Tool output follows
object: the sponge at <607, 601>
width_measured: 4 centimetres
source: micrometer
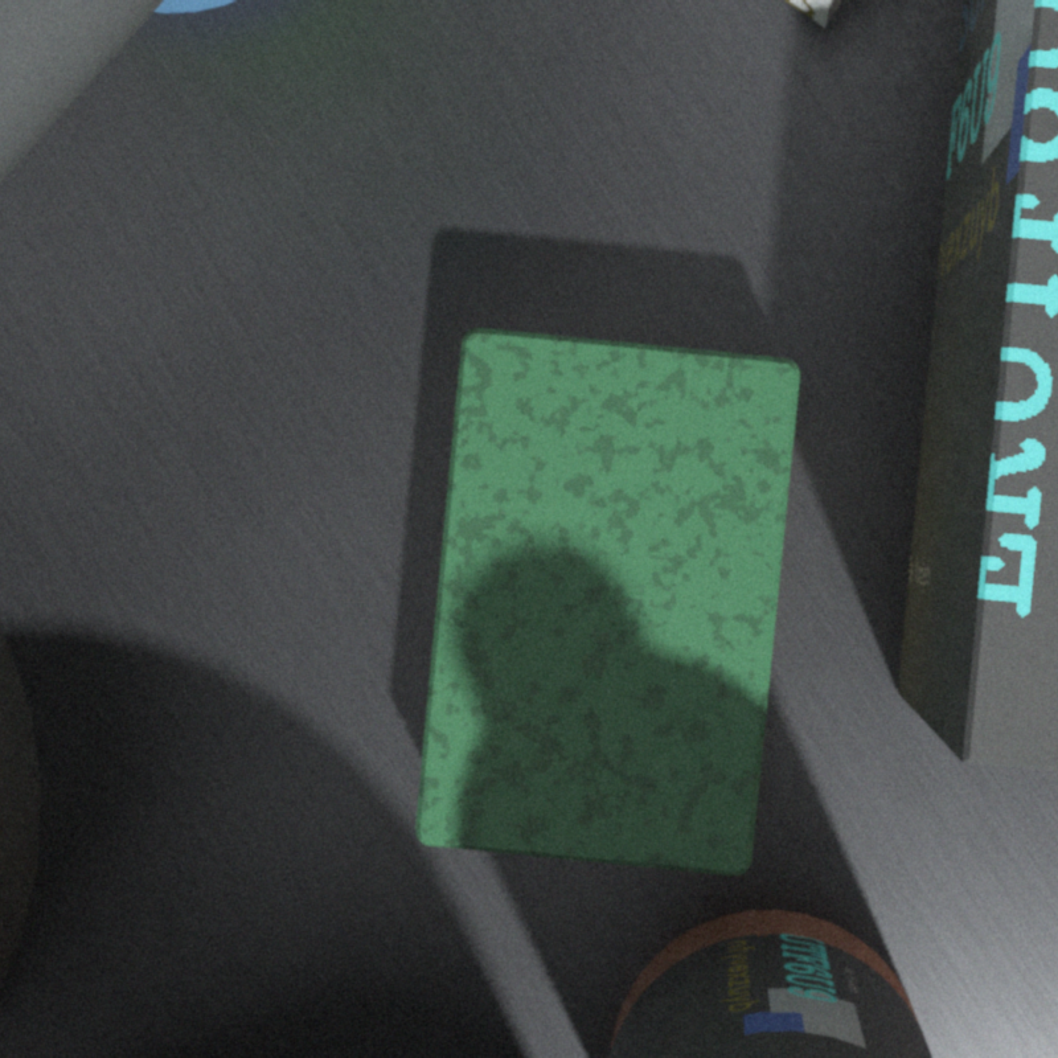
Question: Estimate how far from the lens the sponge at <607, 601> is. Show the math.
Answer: True size = 4.0 cm (from the question)
Opposite edges: (439, 585), (776, 618)
Apparent size = √((776 − 439)² + (618 − 585)²) = 339 px
Focal length ≈ 1420 px
Depth = focal length × true size ÷ apparent size = 1420 × 4.0 ÷ 339 = 16.8 cm
